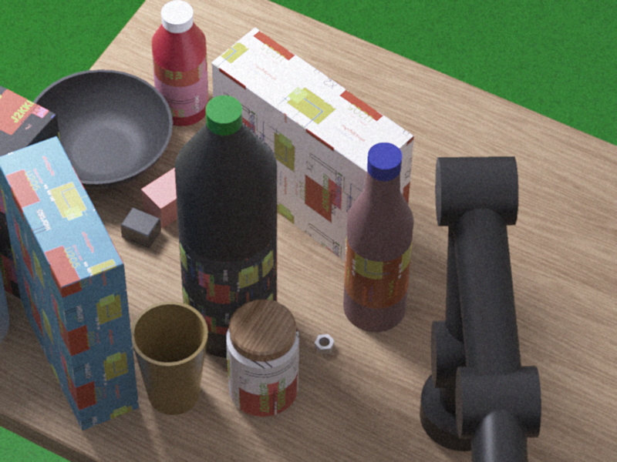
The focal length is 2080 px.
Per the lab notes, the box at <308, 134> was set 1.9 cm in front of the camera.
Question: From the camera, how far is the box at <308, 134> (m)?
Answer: Roughly 1.9 metres. The 1.9 cm figure must have the wrong number or unit.

